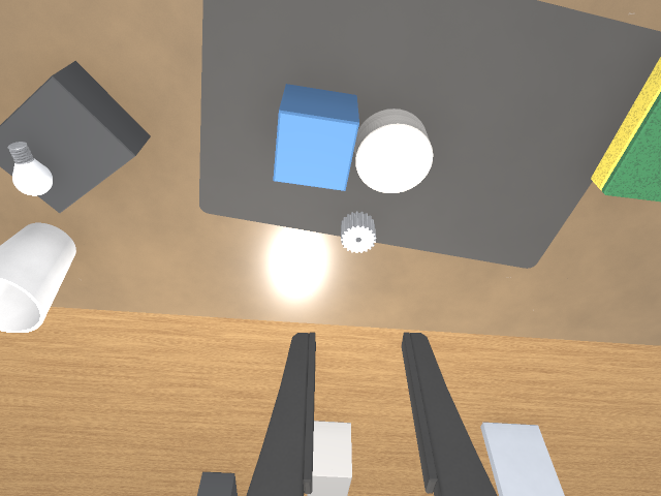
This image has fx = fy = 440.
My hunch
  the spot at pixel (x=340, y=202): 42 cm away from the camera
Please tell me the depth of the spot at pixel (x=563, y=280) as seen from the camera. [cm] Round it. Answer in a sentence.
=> Along the camera's viewing axis, the spot at pixel (x=563, y=280) is 44 cm out.
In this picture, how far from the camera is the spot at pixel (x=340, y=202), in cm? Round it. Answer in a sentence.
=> The spot at pixel (x=340, y=202) sits 38 cm from the camera.
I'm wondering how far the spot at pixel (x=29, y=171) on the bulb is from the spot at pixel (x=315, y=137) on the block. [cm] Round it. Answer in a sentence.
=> Taking depth into account, the spot at pixel (x=315, y=137) on the block and the spot at pixel (x=29, y=171) on the bulb are 20 cm apart.
